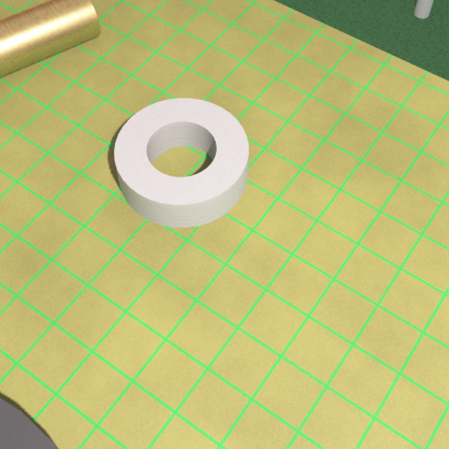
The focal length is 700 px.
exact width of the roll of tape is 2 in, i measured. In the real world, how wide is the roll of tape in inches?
Using the given value, 2 in.
